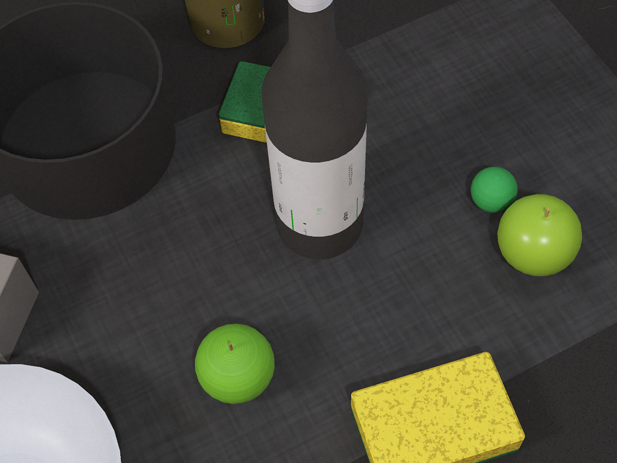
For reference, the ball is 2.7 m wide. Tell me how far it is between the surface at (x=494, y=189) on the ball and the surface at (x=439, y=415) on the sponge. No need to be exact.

0.2 m

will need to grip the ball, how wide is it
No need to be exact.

I think there's been a mix-up: it looks like 0.04 m, not 2.7 m.

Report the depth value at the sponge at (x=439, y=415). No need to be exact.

0.75 m

